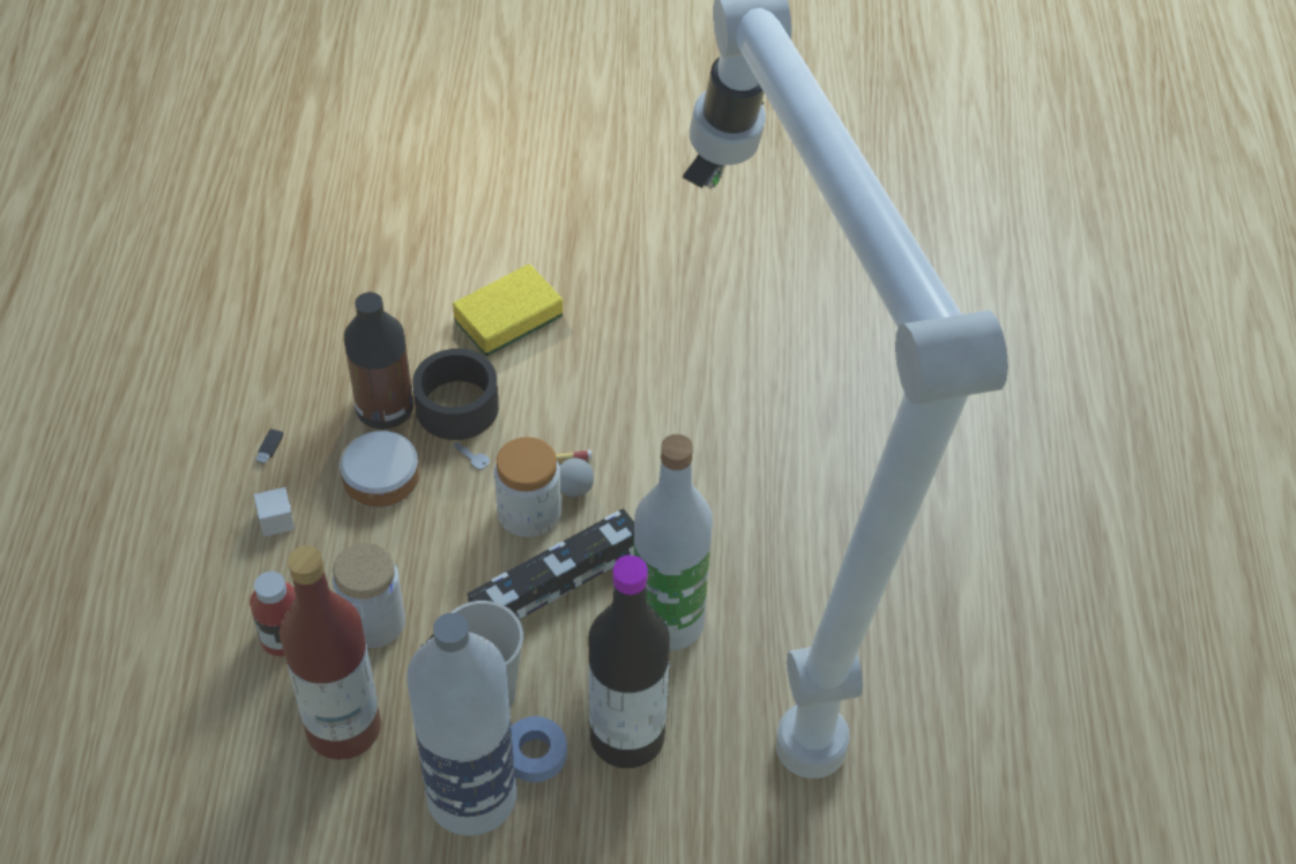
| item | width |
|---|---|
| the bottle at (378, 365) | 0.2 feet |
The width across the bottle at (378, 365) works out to 0.2 feet.
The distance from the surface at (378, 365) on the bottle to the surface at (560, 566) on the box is 1 foot.
